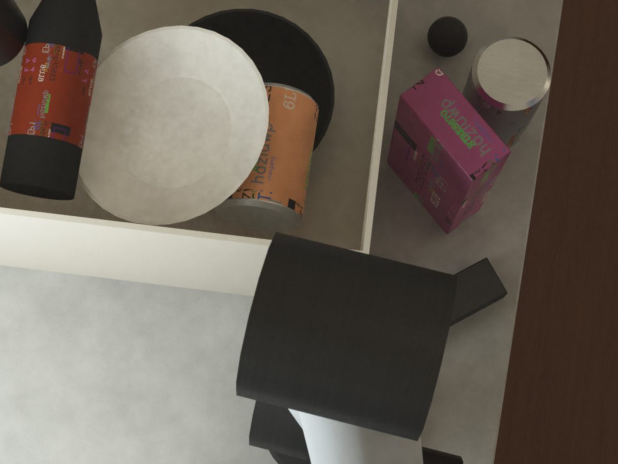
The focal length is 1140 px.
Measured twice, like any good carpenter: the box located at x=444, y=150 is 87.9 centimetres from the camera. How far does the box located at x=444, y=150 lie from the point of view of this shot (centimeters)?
87.9 centimetres
